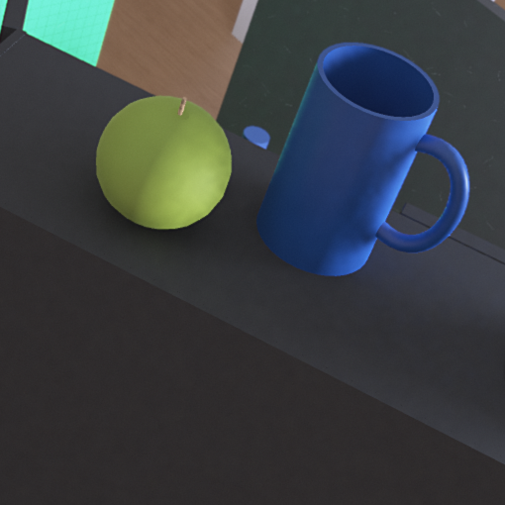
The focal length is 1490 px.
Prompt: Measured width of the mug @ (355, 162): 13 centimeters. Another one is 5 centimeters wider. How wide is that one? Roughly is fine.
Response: 18 centimeters.

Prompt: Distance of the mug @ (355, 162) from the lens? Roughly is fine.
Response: 100 centimeters.

